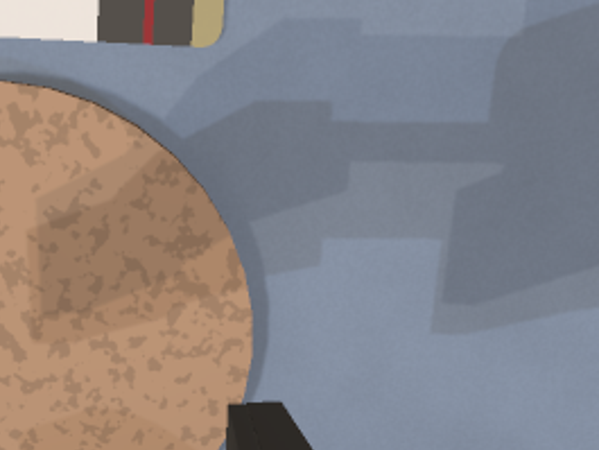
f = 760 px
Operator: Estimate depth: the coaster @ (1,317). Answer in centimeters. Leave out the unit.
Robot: 12.9
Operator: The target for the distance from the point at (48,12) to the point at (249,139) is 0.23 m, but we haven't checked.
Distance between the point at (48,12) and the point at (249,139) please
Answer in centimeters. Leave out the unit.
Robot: 4
